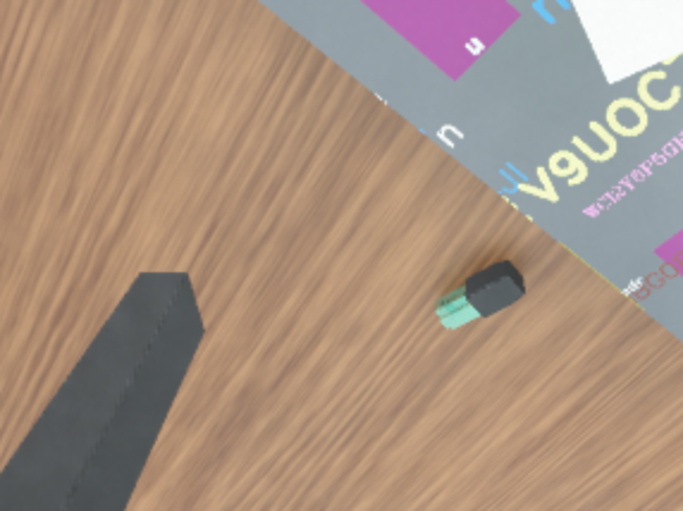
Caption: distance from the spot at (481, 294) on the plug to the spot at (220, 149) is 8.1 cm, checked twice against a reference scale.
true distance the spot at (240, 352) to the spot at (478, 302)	8.3 cm.
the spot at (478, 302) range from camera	20.3 cm.
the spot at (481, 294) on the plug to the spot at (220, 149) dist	8.1 cm.
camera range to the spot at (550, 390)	23.4 cm.
